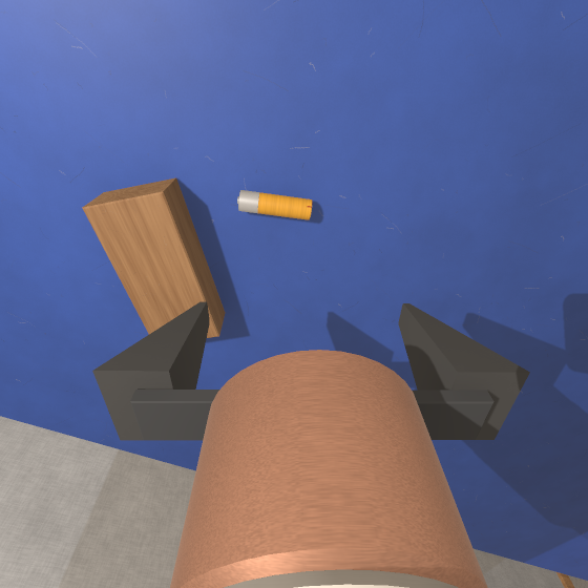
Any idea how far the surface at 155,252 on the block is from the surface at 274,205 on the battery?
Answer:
Approximately 3.4 inches
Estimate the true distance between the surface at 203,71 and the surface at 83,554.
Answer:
Approximately 22.2 inches
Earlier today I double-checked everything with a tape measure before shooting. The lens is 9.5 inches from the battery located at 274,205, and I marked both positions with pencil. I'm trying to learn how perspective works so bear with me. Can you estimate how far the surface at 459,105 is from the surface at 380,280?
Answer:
Approximately 5.2 inches
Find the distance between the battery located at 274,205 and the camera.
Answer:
9.5 inches
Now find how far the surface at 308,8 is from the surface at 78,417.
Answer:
Approximately 16.3 inches
